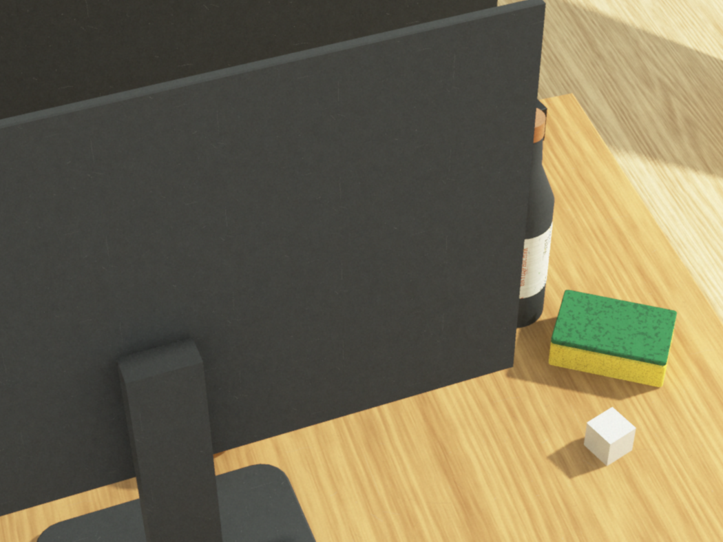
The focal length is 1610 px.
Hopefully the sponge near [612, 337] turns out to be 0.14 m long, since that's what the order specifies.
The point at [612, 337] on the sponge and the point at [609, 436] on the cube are 0.11 m apart.
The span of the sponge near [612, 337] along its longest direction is 0.11 m.
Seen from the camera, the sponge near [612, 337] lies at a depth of 1.46 m.
